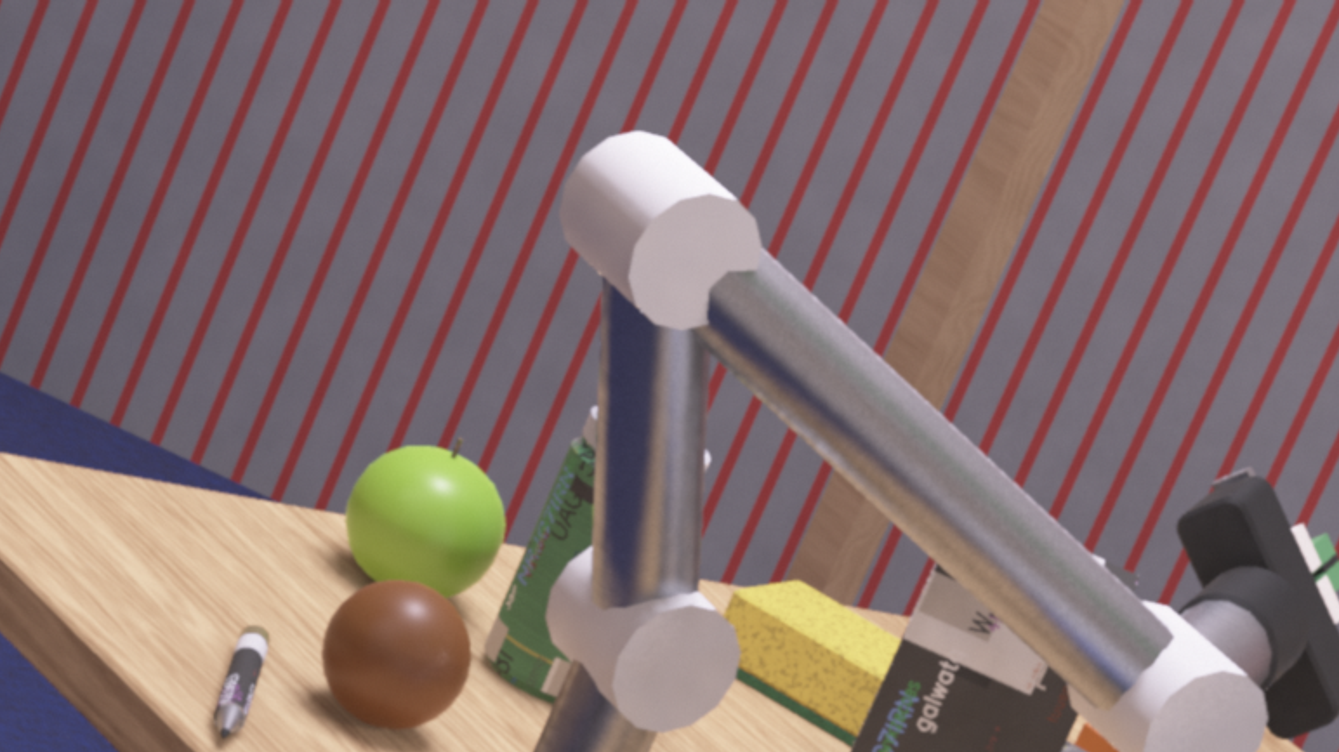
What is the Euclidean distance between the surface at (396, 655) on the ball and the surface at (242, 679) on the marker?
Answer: 0.07 m.
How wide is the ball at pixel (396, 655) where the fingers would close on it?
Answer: 0.07 m.
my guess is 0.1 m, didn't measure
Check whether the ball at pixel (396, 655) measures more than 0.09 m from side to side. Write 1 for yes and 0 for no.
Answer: 0
